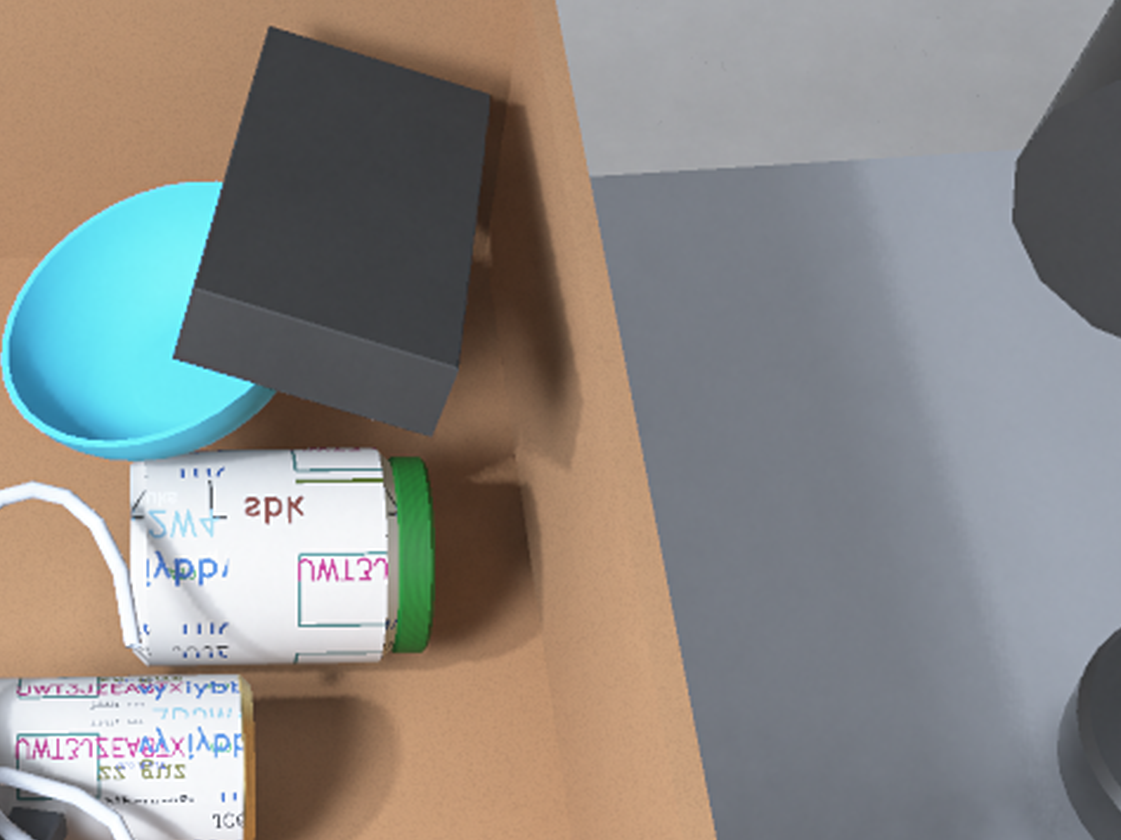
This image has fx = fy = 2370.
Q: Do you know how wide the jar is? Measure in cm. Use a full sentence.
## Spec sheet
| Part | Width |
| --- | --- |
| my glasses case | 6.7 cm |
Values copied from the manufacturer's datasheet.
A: The jar has a width of 12 cm.
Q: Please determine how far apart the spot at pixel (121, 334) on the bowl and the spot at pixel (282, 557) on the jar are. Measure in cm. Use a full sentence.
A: Between the spot at pixel (121, 334) on the bowl and the spot at pixel (282, 557) on the jar, the distance is 14 cm.
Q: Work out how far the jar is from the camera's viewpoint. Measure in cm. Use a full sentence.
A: The camera is separated from the jar by 94.3 cm.
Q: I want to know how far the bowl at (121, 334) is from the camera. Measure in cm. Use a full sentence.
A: The bowl at (121, 334) sits 102 cm from the camera.
